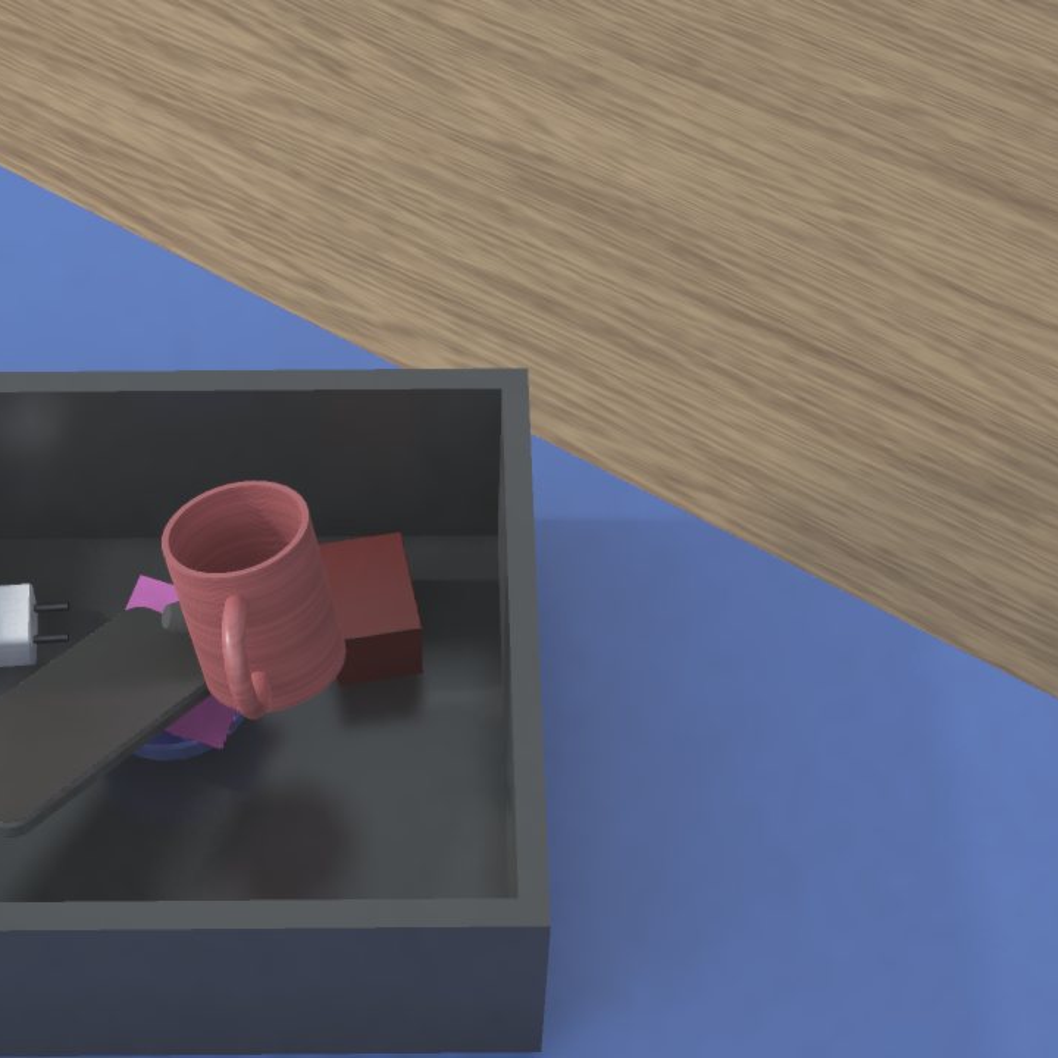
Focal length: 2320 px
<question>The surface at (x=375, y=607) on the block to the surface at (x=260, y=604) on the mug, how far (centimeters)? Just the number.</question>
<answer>14.1</answer>
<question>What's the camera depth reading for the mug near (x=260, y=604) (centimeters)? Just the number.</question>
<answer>99.8</answer>
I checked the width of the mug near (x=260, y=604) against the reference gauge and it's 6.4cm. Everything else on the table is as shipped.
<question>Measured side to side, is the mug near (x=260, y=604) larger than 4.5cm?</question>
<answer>yes</answer>
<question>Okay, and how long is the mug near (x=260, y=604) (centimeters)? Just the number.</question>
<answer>10.3</answer>
